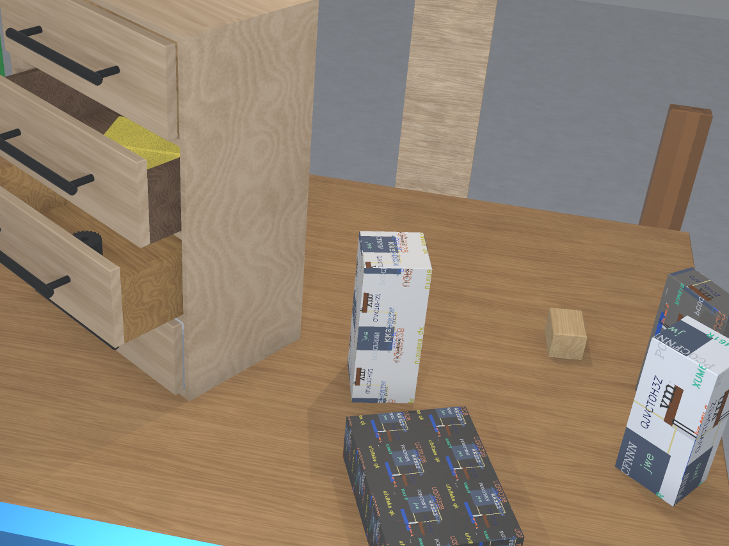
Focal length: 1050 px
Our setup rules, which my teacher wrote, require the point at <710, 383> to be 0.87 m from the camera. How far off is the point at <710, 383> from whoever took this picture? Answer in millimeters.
1040 mm.

